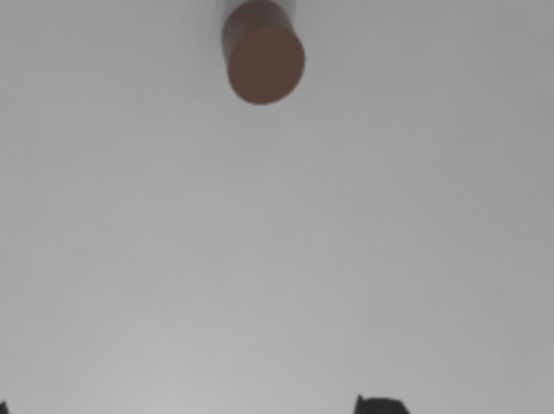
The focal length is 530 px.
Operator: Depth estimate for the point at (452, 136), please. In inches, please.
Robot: ~9.3 inches
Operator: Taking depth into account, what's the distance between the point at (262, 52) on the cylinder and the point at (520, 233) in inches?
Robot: ~6.4 inches
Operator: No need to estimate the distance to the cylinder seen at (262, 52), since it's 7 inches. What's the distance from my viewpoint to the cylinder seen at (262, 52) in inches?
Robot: 7 inches
